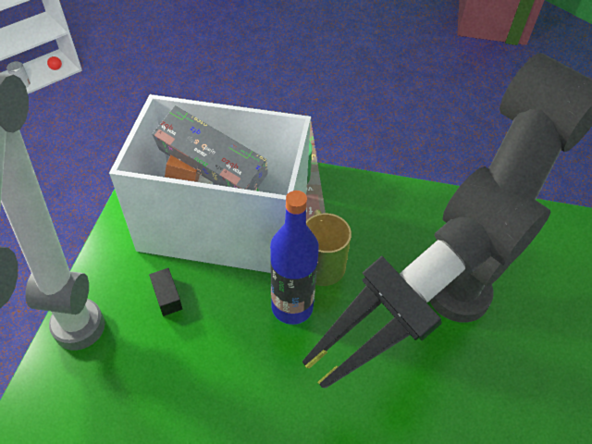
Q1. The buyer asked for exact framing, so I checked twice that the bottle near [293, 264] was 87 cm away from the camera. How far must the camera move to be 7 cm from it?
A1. 80 cm

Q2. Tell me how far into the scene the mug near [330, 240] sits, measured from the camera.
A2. 109.3 cm

